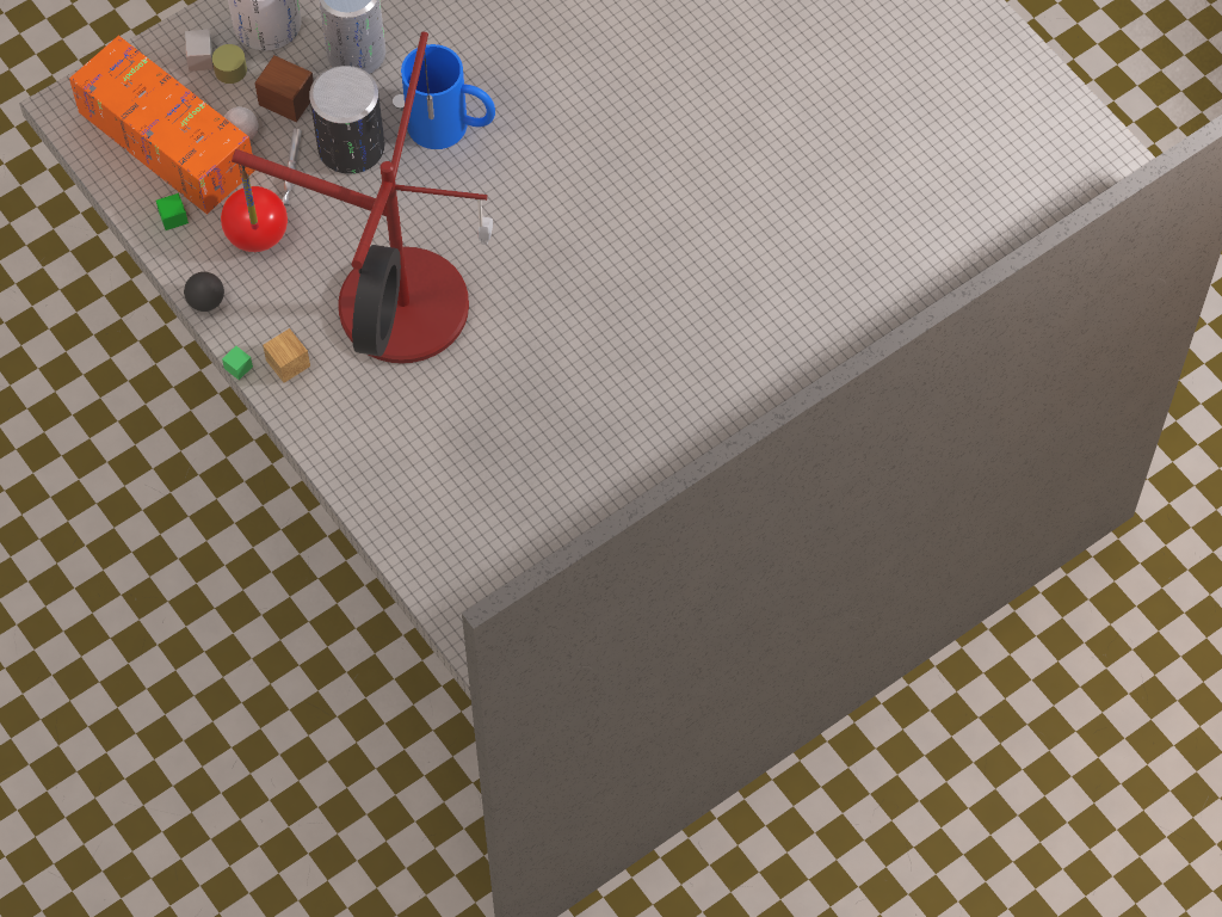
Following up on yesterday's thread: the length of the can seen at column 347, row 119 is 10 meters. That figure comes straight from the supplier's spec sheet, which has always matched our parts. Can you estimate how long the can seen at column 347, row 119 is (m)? That 10 meters doesn't fit this picture. I'd estimate 0.12 meters.
